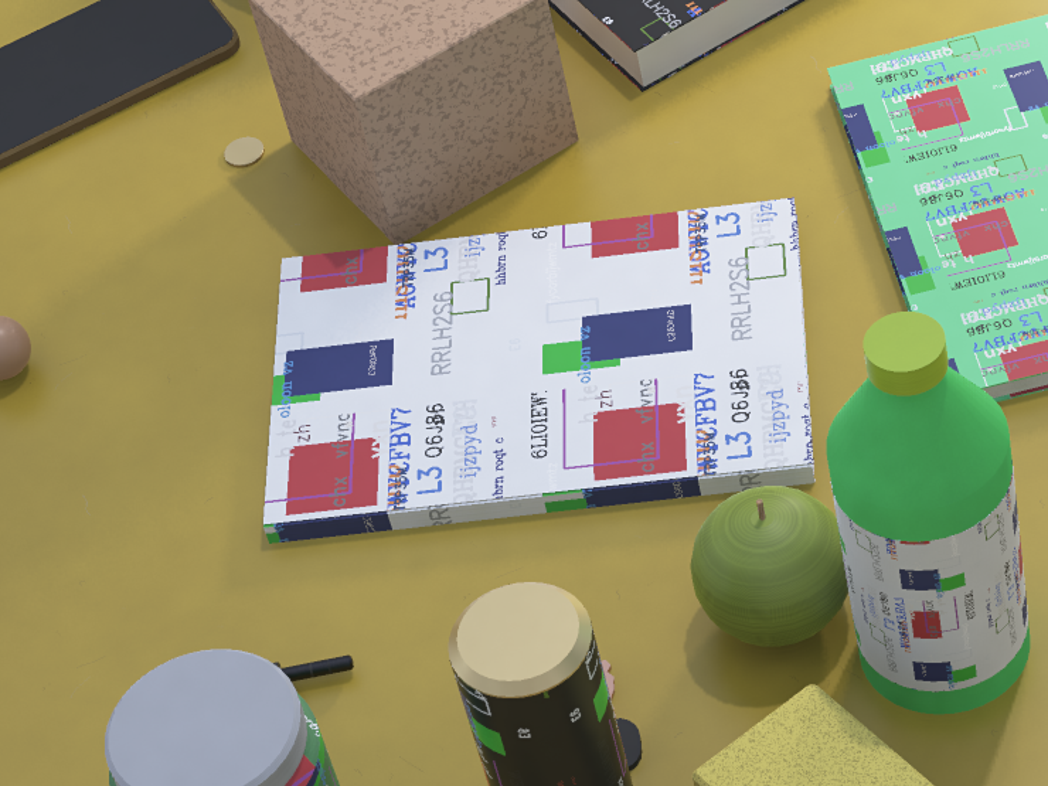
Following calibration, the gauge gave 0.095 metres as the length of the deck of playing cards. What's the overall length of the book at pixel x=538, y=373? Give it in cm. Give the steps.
Depth ≈ 151.2 cm
Endpoints: (272, 399), (804, 340)
Apparent span = √((804 - 272)² + (399 - 340)²) = 535 px
Focal length ≈ 3470 px
True span = depth × apparent span / focal length = 151.2 × 535 / 3470 = 23.3 cm
